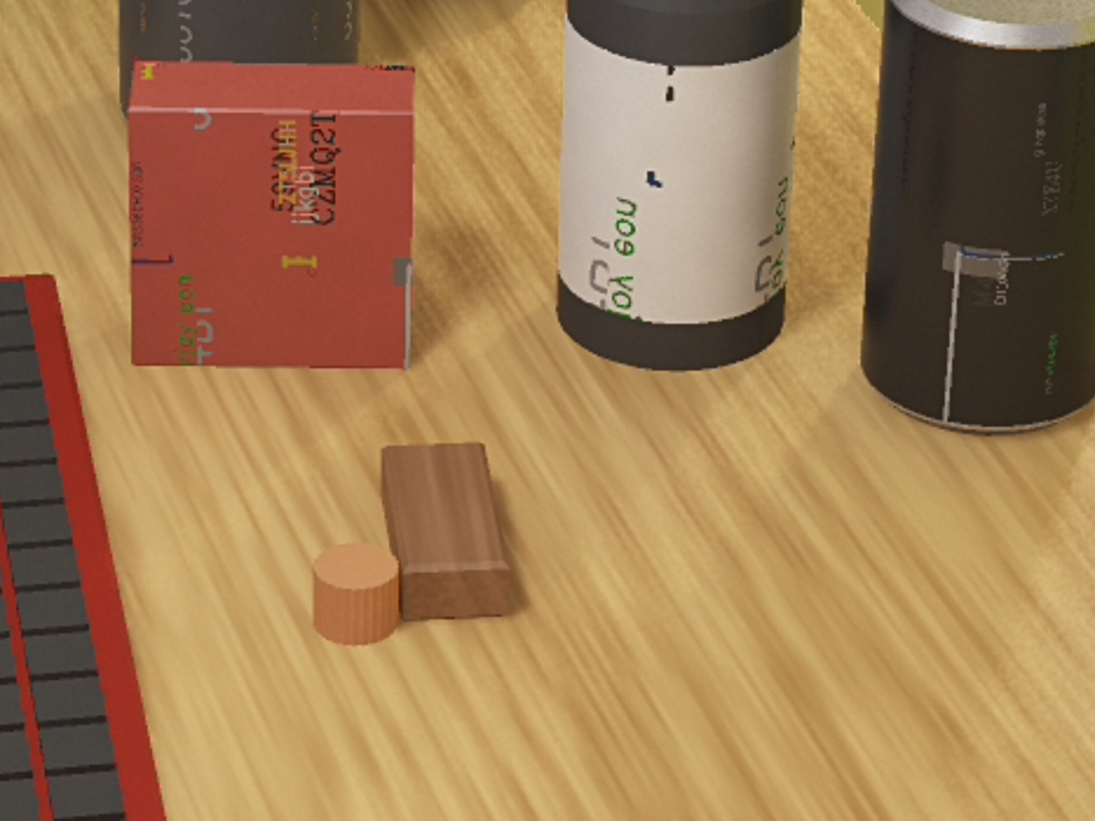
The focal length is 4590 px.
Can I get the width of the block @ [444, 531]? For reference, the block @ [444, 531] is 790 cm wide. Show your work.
790 cm can't be right, so I'll go by the picture.
Depth ≈ 113.9 cm
Edge pixels: (391, 540), (497, 522)
Span in pixels = √((497 − 391)² + (540 − 522)²) = 108 px
Actual span = depth × span in pixels ÷ focal length = 113.9 × 108 ÷ 4590 = 2.7 cm
